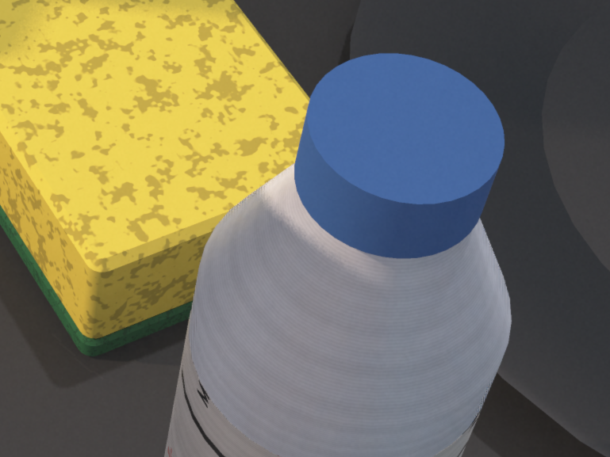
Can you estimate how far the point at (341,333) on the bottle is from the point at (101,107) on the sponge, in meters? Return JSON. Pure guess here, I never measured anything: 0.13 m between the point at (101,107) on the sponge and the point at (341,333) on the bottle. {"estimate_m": 0.14}
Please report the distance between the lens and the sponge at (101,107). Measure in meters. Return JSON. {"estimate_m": 0.4}
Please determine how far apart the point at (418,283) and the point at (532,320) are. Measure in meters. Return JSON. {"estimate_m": 0.14}
